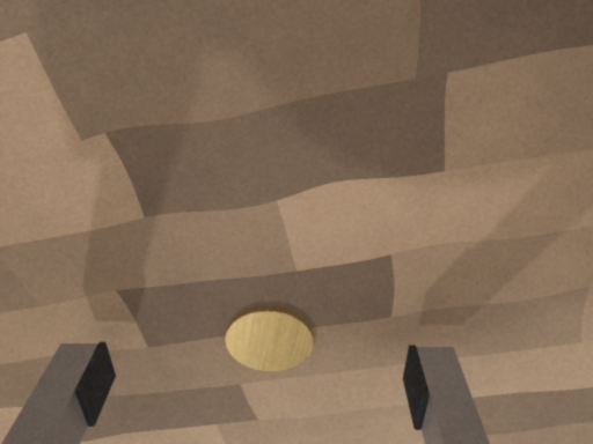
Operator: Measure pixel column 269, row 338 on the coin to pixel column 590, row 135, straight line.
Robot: Around 3.4 inches
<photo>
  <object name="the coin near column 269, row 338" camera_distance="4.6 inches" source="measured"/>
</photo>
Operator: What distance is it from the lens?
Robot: 4.6 inches
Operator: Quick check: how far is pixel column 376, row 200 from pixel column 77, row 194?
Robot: Around 2.5 inches
